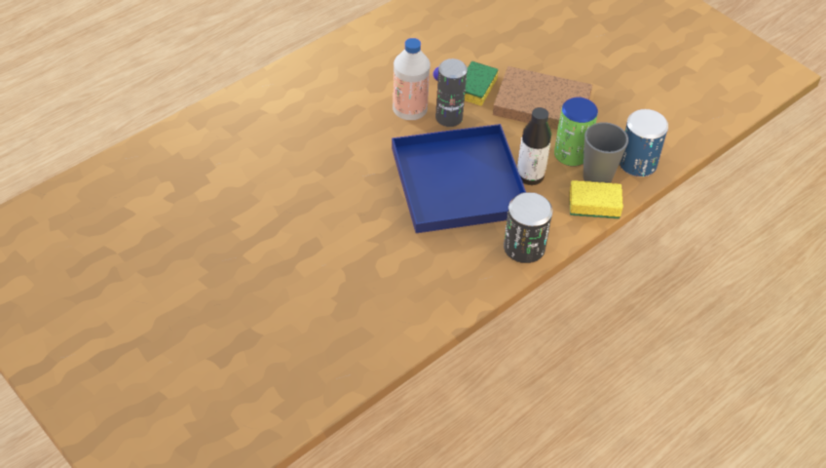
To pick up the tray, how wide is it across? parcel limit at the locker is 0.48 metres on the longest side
approx. 0.22 metres
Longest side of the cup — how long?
approx. 0.11 metres
